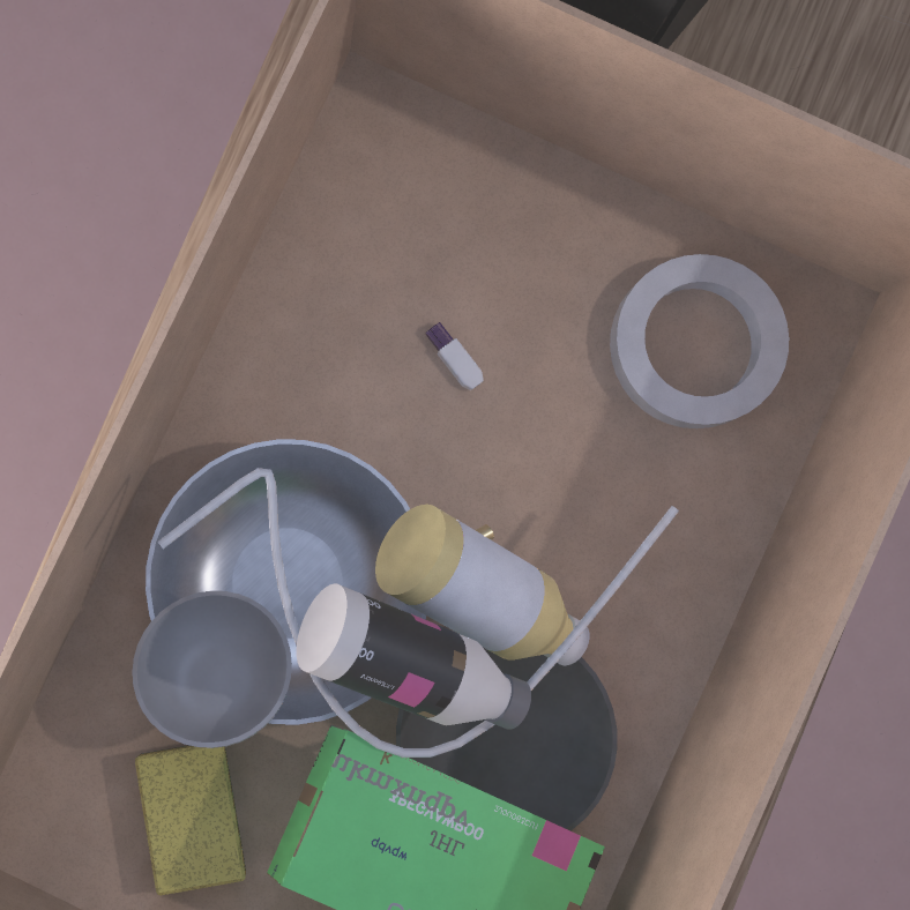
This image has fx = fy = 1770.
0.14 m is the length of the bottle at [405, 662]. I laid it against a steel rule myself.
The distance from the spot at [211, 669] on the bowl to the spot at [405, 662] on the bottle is 0.16 m.
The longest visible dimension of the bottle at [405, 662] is 0.14 m.
